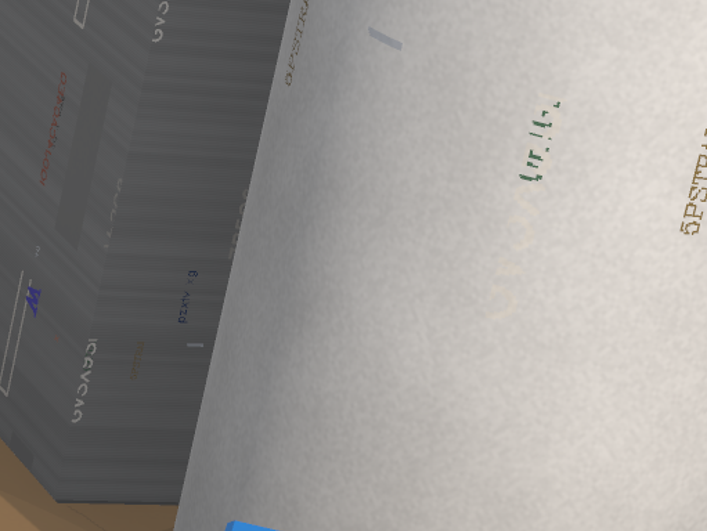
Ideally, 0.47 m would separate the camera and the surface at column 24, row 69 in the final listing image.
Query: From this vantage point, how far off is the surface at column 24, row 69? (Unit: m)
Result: 0.531 m
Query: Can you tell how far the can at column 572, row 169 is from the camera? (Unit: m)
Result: 0.441 m
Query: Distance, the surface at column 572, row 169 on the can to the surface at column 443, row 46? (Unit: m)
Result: 0.02 m
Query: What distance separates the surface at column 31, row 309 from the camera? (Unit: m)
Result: 0.525 m
